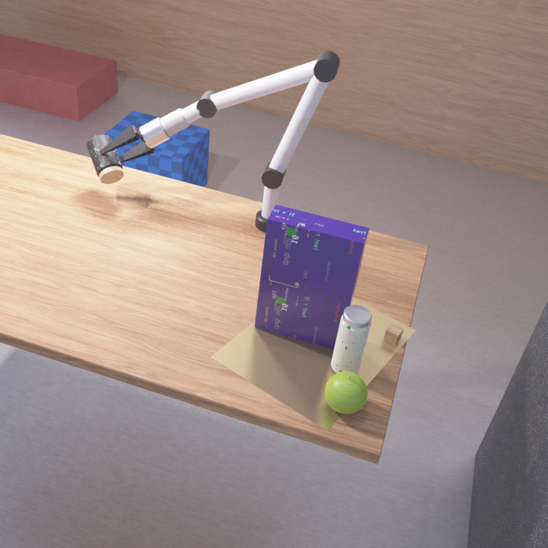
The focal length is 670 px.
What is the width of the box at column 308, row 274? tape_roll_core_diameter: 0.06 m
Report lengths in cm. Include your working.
Depth ~ 134.3 cm
Edges: (261, 266), (354, 289)
Size in pixels = sqrt((354 - 261)**2 + (289 - 266)**2) = 96 px
Actual size = depth * size in pixels / focal length = 134.3 * 96 / 670 = 19.2 cm
